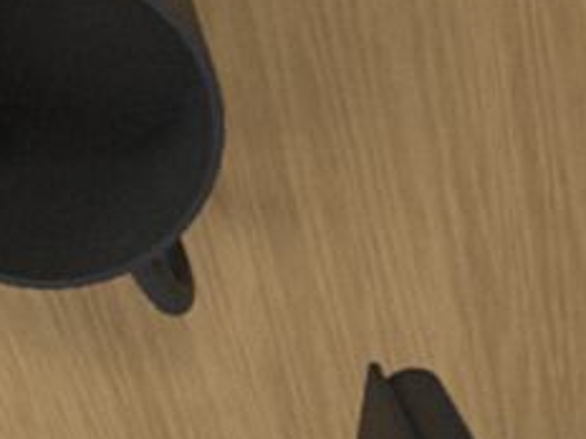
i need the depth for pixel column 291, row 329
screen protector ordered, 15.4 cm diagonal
Around 33.9 cm.

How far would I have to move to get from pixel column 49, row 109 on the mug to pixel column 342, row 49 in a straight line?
Approximately 10.2 cm.

